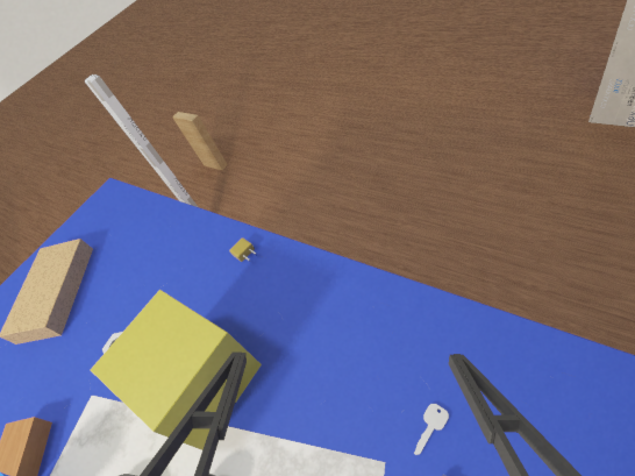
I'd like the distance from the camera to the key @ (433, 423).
about 392 mm
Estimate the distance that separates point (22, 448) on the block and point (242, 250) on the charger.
about 346 mm
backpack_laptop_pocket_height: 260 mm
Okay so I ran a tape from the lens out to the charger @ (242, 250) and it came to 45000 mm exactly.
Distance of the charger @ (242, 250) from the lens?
45000 mm can't be right. It looks like about 573 mm.
